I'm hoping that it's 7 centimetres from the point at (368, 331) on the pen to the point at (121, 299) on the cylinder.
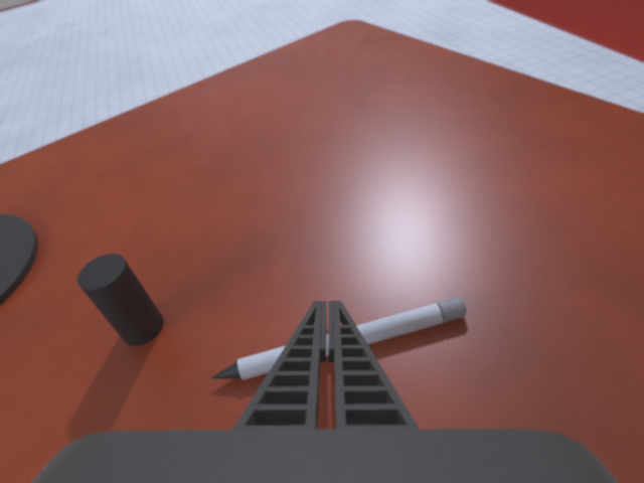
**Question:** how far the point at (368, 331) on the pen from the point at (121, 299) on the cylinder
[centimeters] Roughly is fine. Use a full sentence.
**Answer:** In the real scene, the point at (368, 331) on the pen and the point at (121, 299) on the cylinder are separated by 9 centimetres, point to point.

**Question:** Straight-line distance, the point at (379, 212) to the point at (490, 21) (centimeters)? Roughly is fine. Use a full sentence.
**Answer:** Between the point at (379, 212) and the point at (490, 21), the distance is 24 centimetres.

